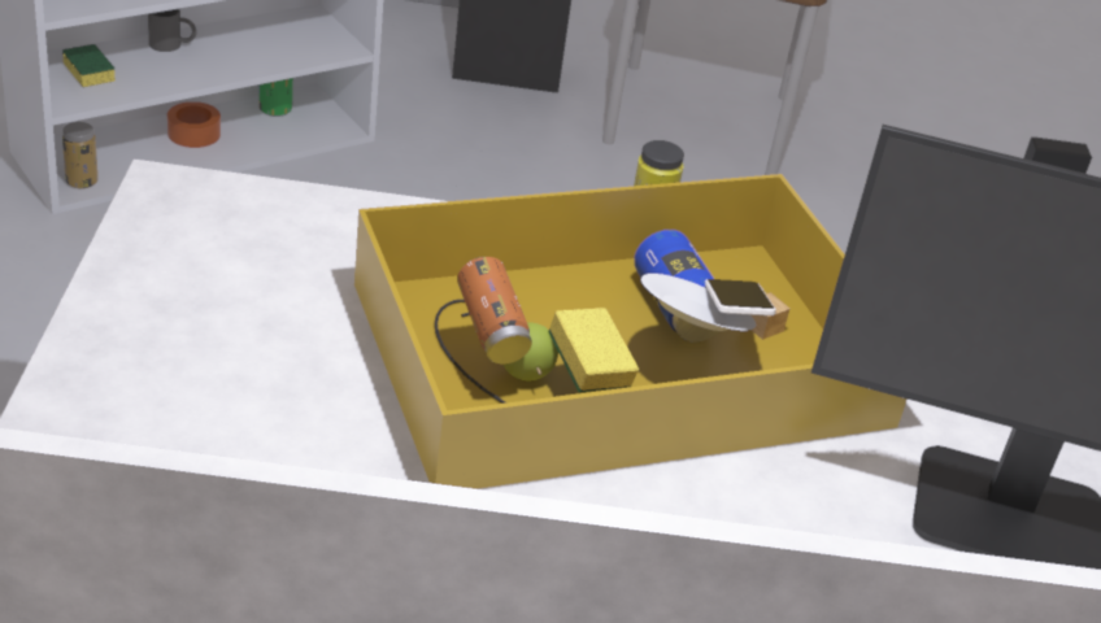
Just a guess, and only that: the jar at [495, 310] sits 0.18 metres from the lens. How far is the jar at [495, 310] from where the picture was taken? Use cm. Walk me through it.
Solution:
Real size ≈ 13.5 cm
Edge pixels: (474, 260), (515, 361)
Apparent size = √((515 - 474)² + (361 - 260)²) = 109 px
Focal length ≈ 1570 px
Distance = focal length · real size / apparent size = 1570 · 13.5 / 109 = 194.4 cm
